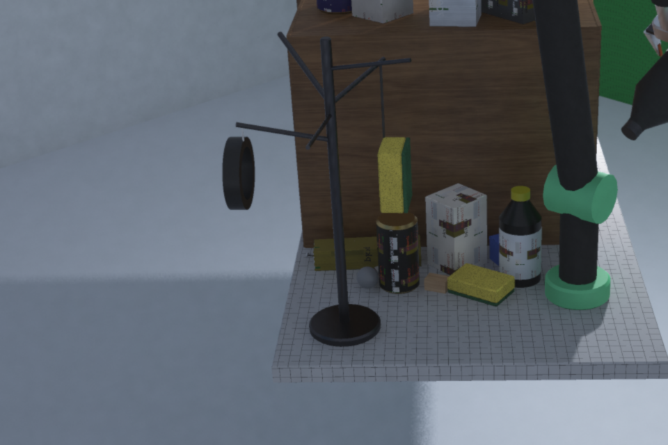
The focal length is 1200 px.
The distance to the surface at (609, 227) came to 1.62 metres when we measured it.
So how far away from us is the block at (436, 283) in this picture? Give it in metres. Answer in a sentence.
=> That's 1.49 metres.
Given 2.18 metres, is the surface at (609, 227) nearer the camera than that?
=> Yep
